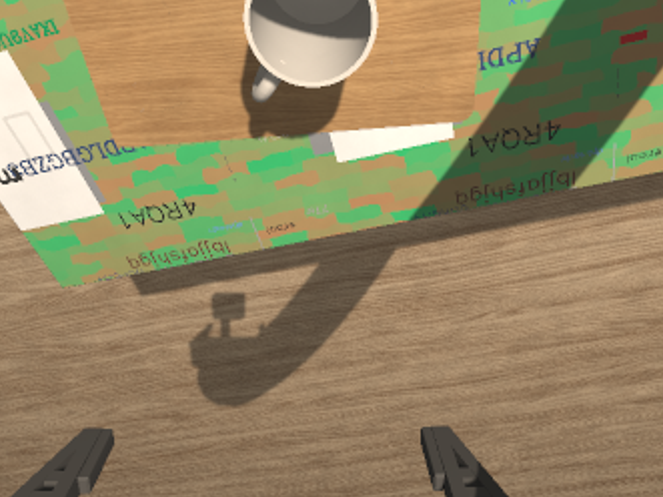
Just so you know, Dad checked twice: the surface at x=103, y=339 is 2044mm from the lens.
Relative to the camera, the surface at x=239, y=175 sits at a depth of 633mm.
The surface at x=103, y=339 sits 2044mm from the camera.
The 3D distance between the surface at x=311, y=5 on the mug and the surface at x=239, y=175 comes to 189mm.
